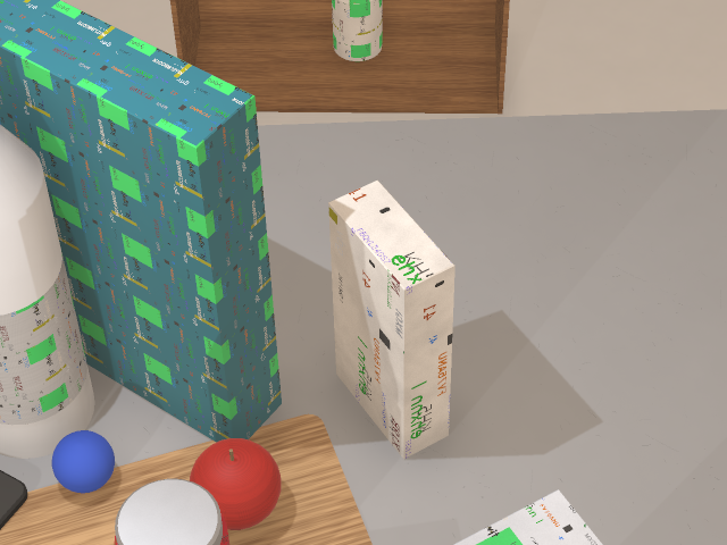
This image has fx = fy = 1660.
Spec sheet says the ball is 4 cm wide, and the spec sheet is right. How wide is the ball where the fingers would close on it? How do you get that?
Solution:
Physical size = 4.0 cm (your figure)
No estimate is needed, so the answer is 4.0 cm.
